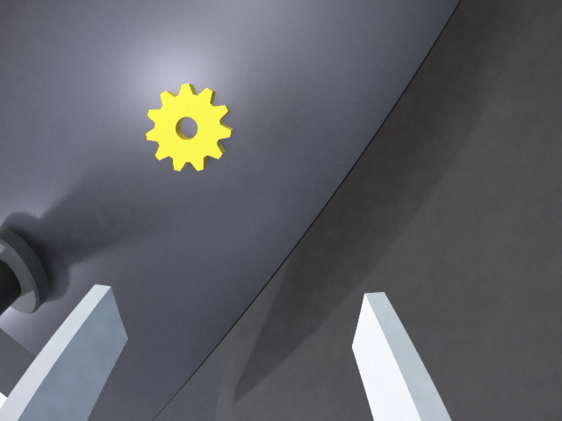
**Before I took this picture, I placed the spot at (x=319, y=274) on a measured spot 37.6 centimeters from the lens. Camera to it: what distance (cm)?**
37.6 centimeters.

